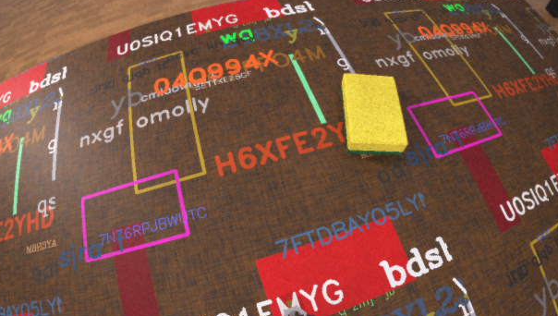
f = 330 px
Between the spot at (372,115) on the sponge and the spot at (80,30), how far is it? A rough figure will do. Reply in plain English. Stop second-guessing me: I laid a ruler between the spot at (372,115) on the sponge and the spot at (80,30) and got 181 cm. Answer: Straight-line distance, the spot at (372,115) on the sponge to the spot at (80,30): 181 cm.
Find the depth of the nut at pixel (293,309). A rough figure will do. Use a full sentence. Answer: Relative to the camera, the nut at pixel (293,309) sits at a depth of 26 cm.
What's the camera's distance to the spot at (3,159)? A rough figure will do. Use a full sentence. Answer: Along the camera's viewing axis, the spot at (3,159) is 34 cm out.
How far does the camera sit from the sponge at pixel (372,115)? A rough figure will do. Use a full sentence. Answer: Along the camera's viewing axis, the sponge at pixel (372,115) is 34 cm out.
